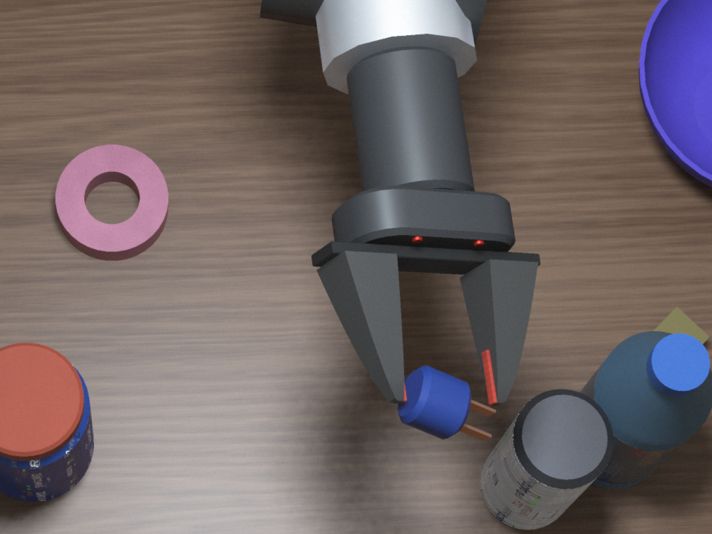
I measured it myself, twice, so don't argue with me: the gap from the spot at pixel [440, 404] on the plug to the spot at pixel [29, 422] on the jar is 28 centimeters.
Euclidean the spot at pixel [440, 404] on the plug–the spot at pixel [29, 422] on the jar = 28 centimeters
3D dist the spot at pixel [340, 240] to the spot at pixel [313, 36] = 38.5 centimeters
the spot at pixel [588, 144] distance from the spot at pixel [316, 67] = 18.9 centimeters
